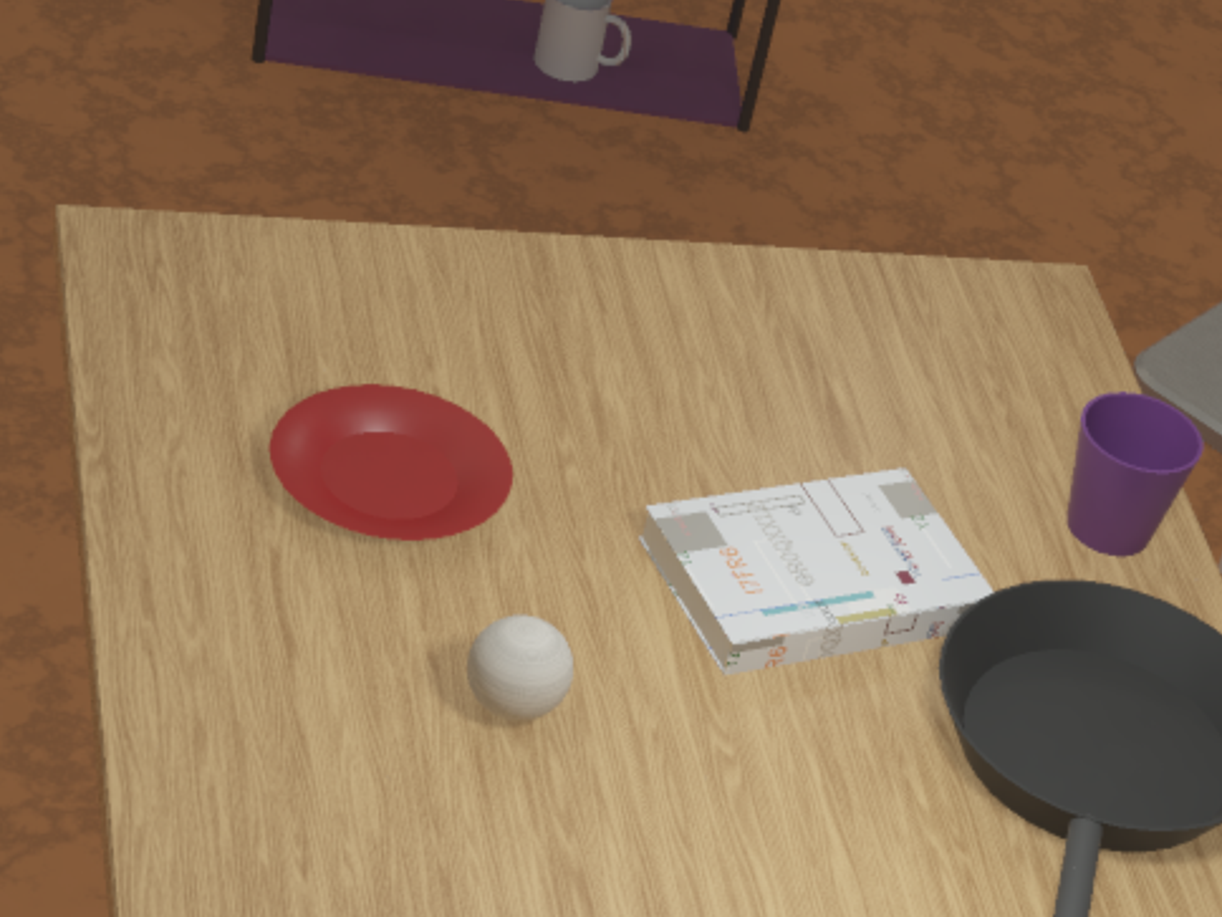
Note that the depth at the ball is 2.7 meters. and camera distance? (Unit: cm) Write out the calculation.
Depth = 270.0 cm (from the question)
There's nothing to calculate: the depth is 270.0 cm.
